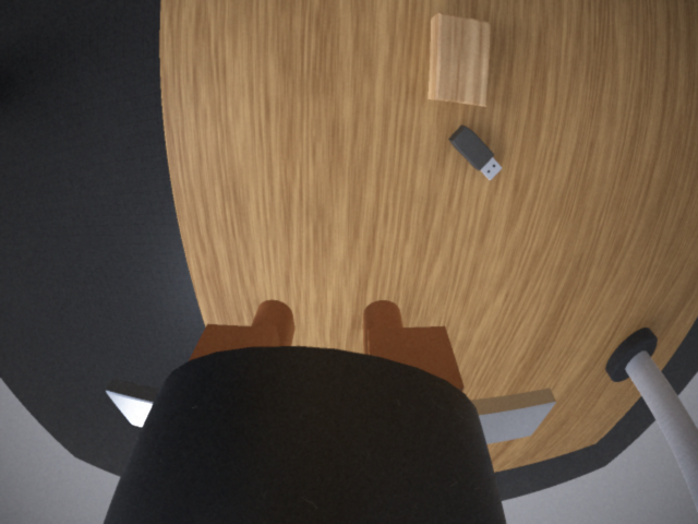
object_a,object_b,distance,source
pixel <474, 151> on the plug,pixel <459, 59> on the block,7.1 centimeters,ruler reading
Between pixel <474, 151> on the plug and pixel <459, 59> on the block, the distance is 7.1 centimeters.
